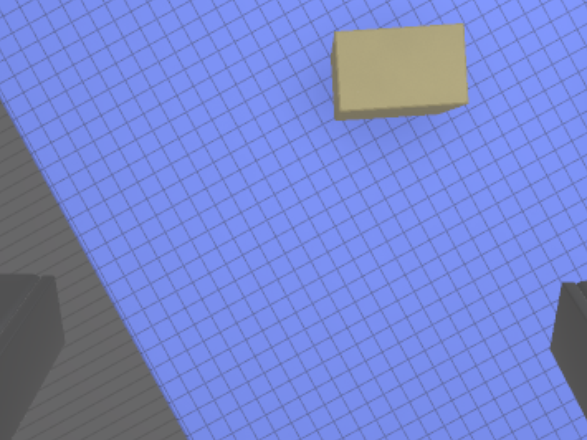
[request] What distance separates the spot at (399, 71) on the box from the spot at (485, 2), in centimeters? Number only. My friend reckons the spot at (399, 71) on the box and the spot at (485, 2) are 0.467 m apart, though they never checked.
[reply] 11
